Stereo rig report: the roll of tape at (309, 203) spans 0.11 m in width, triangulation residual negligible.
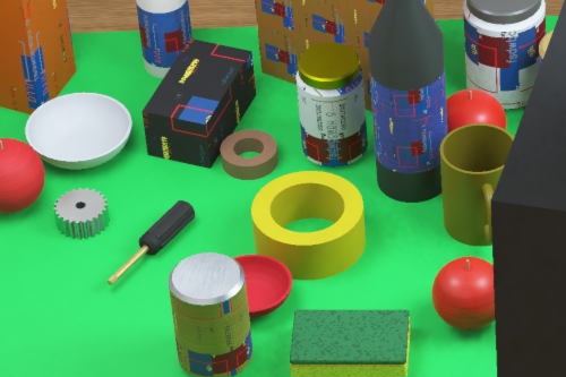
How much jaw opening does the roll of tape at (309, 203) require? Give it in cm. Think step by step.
True size ≈ 11.0 cm (as stated)
There's nothing to calculate: the width is 11.0 cm.
